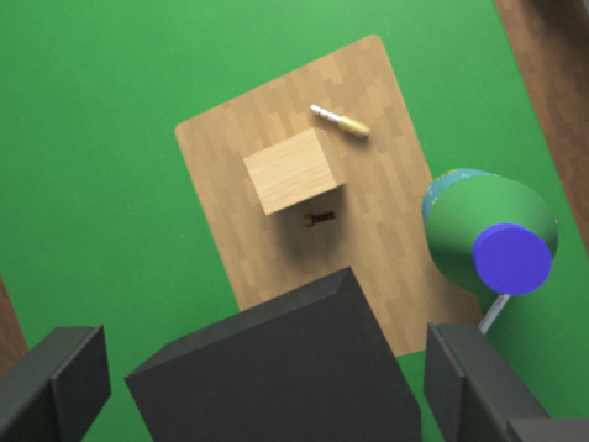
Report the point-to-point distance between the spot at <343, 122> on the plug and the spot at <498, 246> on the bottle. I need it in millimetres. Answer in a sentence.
The 3D distance between the spot at <343, 122> on the plug and the spot at <498, 246> on the bottle comes to 202 mm.

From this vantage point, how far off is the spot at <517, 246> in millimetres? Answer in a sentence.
The camera depth at the spot at <517, 246> is 178 mm.

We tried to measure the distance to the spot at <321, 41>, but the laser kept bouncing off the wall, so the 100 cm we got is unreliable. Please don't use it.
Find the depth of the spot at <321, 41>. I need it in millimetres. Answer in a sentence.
The spot at <321, 41> has a depth from the camera of 357 mm.

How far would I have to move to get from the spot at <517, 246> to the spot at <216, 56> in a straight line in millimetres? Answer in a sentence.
From the spot at <517, 246> to the spot at <216, 56> it is 318 mm.

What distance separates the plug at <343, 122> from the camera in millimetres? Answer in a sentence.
Measured from the camera, the plug at <343, 122> is 352 mm away.

